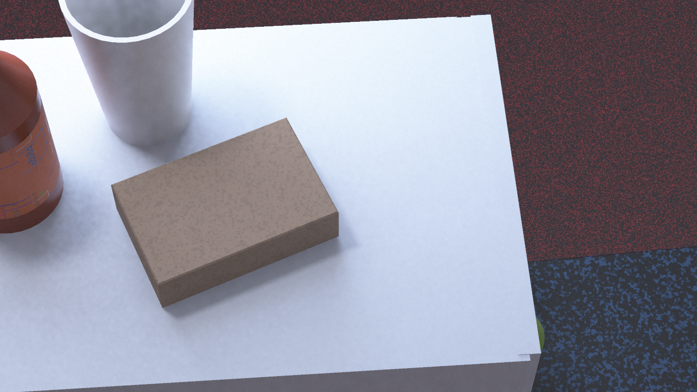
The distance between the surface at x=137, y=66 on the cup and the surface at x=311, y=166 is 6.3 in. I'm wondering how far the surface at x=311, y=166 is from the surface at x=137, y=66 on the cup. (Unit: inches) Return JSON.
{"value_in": 6.3}
